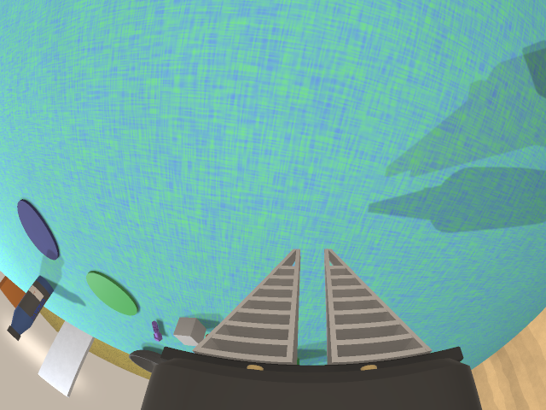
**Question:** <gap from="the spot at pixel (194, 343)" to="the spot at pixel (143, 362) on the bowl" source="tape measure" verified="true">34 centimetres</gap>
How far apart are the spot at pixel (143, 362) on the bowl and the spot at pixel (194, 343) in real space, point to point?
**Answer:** 34 centimetres

